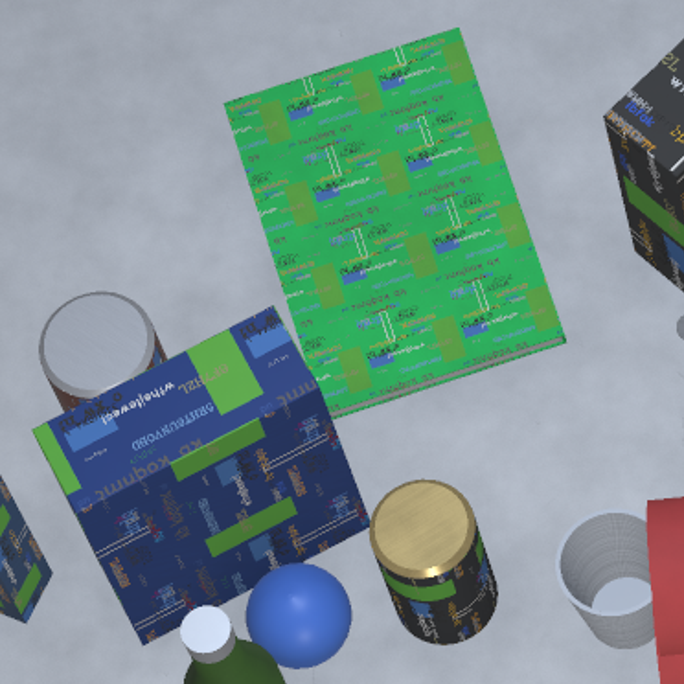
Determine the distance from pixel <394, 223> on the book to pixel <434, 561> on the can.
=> 1 foot
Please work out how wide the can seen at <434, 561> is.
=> 0.2 feet
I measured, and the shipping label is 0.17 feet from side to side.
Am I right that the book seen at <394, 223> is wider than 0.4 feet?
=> yes
